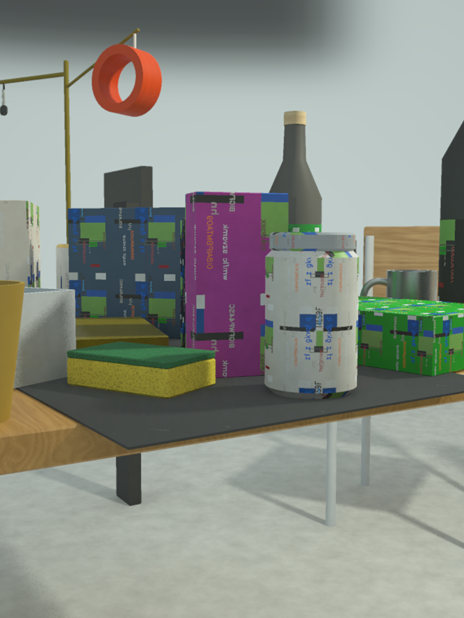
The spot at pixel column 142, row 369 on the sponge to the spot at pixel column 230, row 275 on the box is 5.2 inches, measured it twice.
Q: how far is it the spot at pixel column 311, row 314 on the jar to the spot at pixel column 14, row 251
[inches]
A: 21 inches
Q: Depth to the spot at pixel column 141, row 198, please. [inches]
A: 154.7 inches
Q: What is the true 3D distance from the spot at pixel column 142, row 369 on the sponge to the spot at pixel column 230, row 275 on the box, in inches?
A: 5.2 inches
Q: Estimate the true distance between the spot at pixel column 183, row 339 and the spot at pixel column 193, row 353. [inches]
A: 8.7 inches
